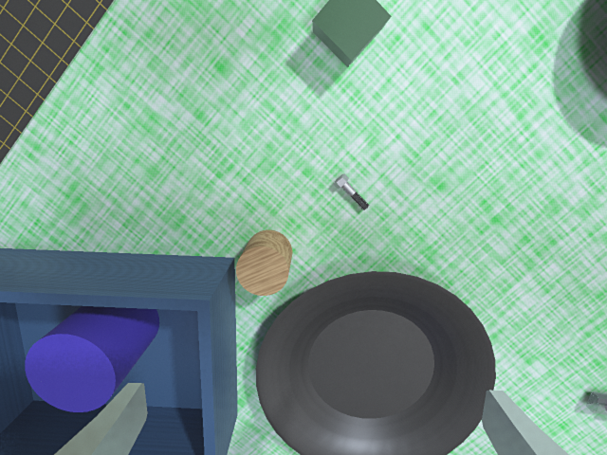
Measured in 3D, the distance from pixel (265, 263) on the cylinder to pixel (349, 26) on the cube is 12.4 cm.
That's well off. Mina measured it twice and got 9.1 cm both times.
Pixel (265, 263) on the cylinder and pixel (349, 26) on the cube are 9.1 cm apart.
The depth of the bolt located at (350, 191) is 16.3 cm.
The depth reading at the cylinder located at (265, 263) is 15.3 cm.
